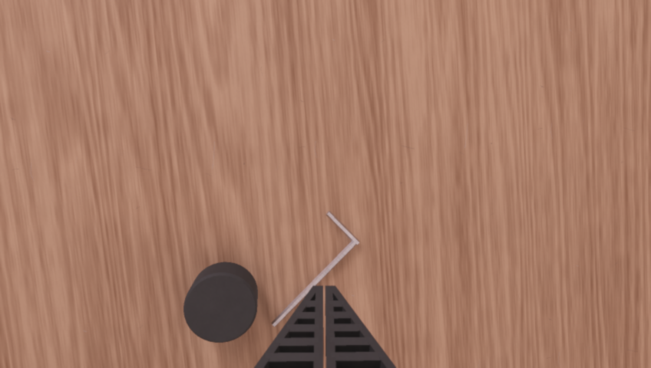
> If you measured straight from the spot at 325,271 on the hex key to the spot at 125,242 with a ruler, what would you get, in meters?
0.118 m.
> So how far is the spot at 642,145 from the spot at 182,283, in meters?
0.317 m.
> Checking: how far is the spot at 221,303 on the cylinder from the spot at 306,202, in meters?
0.075 m.
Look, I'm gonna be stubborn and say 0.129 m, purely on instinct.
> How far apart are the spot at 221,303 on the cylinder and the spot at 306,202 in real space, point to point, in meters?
0.075 m.
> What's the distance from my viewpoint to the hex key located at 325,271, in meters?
0.248 m.
